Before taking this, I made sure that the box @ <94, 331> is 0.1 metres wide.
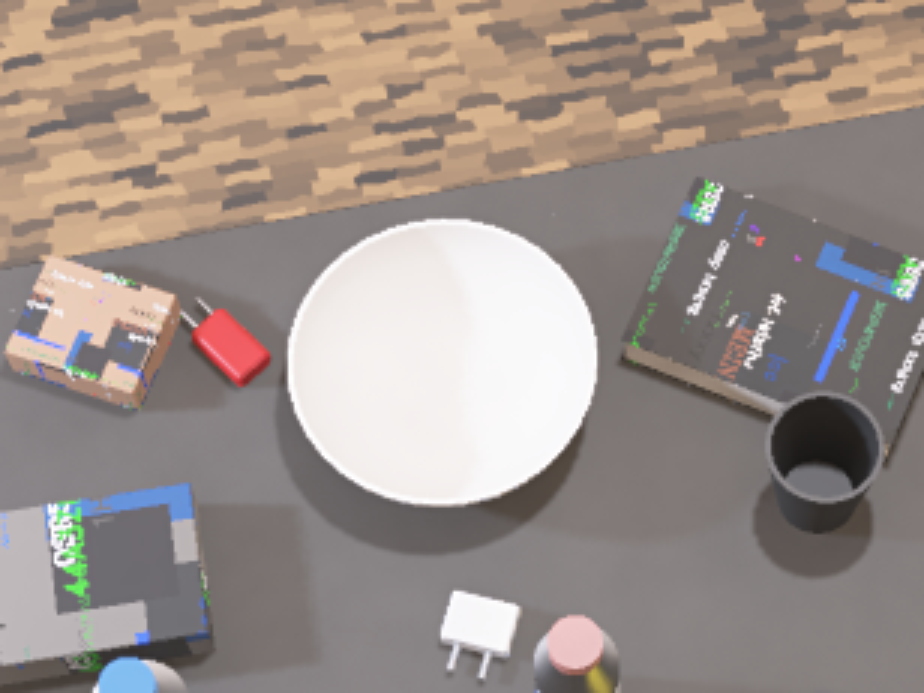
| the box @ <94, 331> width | 0.1 metres. |
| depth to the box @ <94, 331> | 2.1 metres. |
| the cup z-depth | 2.1 metres. |
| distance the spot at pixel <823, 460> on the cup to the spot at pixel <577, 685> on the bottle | 0.3 metres. |
